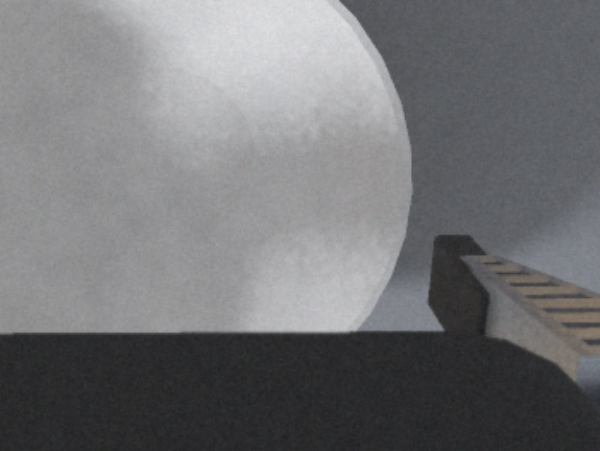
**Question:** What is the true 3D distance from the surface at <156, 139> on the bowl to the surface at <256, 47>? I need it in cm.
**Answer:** approx. 5.9 cm

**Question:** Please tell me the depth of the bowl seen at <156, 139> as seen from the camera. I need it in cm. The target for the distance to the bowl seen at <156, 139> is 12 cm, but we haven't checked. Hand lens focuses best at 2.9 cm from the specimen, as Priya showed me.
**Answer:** approx. 29.6 cm

